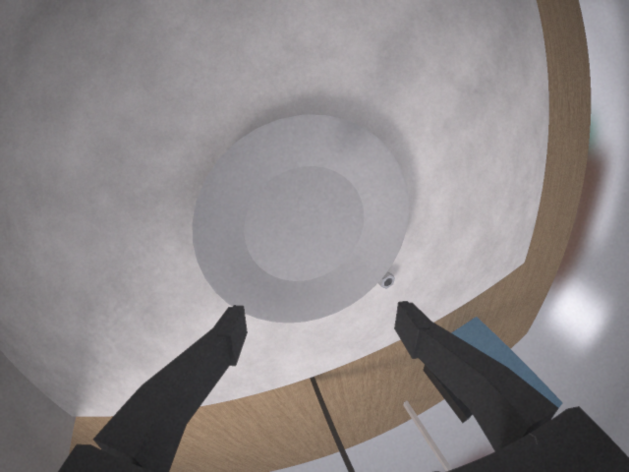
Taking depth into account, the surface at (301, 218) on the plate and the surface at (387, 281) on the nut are 154 millimeters apart.
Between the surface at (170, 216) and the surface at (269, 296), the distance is 130 millimeters.
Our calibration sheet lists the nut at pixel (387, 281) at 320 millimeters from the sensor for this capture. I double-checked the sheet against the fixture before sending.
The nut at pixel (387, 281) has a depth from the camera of 320 millimeters.
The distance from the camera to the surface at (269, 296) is 261 millimeters.
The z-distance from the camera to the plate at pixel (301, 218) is 243 millimeters.
